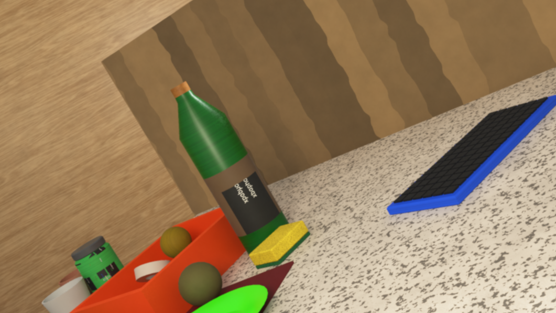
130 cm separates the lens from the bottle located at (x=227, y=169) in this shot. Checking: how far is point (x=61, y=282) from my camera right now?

roughly 161.5 cm

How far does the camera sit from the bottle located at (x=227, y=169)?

130 cm

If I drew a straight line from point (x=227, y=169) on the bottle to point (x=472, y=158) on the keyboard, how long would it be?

roughly 45.7 cm

